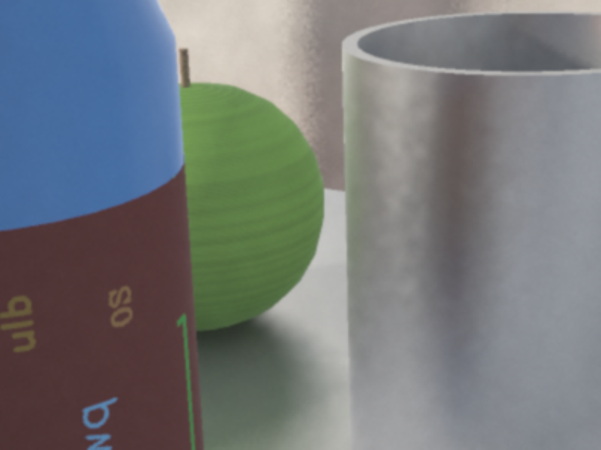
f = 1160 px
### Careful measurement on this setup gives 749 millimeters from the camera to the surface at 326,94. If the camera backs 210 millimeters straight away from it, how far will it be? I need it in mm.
959 millimeters

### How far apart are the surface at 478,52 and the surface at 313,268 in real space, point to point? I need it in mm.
147 millimeters

